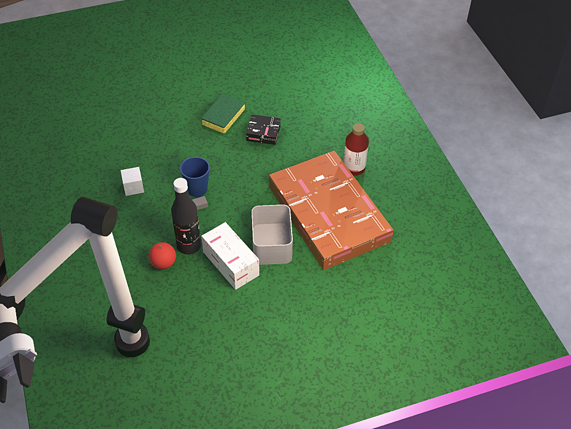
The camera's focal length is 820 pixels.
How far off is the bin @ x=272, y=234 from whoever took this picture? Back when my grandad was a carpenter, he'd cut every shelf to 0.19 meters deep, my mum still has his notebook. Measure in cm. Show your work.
Physical size ≈ 14.7 cm
Endpoints: (271, 205), (273, 263)
Apparent size = √((273 - 271)² + (263 - 205)²) = 58 px
Distance = focal length × physical size / apparent size = 820 × 14.7 / 58 = 207.8 cm
